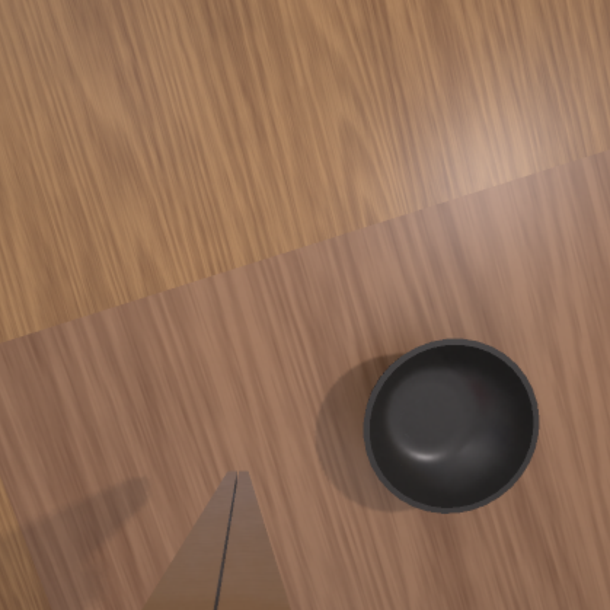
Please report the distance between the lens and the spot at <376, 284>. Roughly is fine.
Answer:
Close to 23 cm.
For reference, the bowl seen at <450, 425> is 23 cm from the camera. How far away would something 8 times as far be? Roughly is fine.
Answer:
It works out to 184 cm.
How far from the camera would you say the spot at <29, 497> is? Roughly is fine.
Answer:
The depth is 20 cm.
